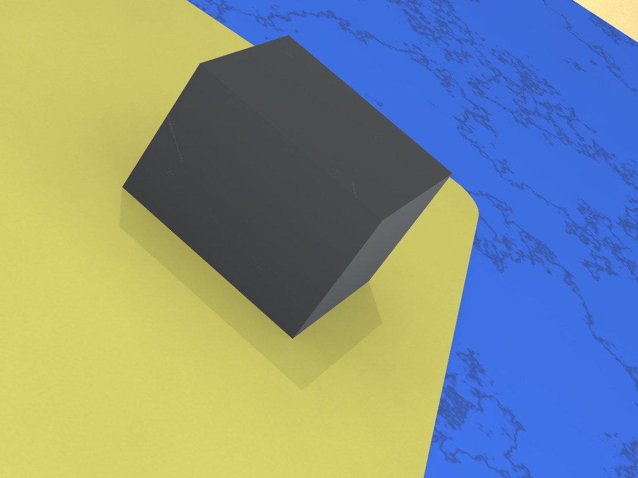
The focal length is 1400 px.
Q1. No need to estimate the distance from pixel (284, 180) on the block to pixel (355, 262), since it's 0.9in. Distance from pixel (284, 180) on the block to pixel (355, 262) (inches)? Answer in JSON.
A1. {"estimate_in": 0.9}

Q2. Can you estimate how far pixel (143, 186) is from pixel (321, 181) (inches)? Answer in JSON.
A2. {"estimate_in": 1.7}

